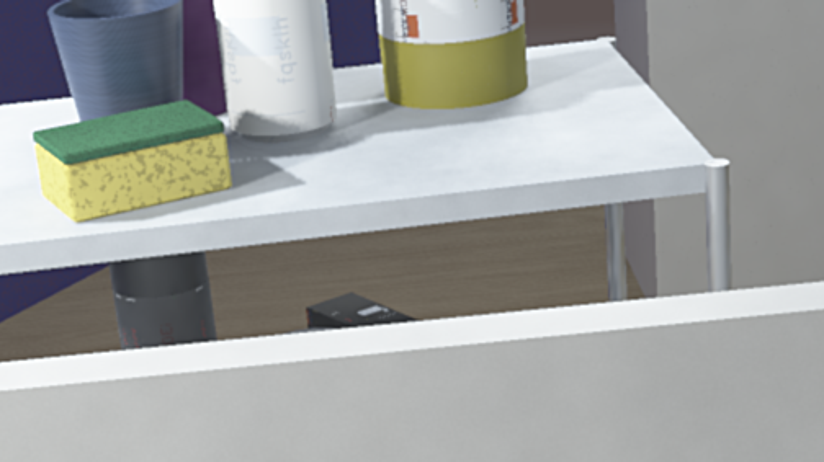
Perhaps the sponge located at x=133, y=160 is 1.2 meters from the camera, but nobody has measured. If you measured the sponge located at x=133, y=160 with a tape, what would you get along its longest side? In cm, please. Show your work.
Depth ≈ 104.7 cm
Opposite edges: (39, 180), (227, 142)
Span in pixels = √((227 − 39)² + (180 − 142)²) = 192 px
Focal length ≈ 1980 px
True span = depth × span in pixels ÷ focal length = 104.7 × 192 ÷ 1980 = 10.2 cm
